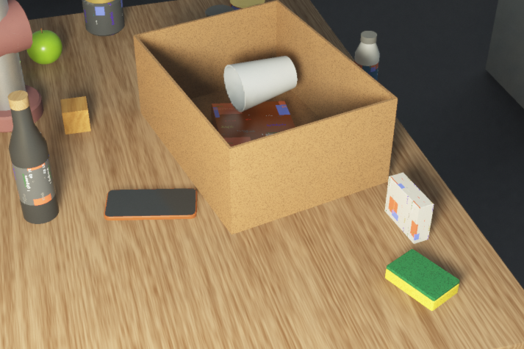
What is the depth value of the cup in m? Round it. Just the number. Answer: 1.6
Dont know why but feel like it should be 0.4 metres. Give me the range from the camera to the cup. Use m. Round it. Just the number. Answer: 1.6
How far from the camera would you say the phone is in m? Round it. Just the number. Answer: 1.4
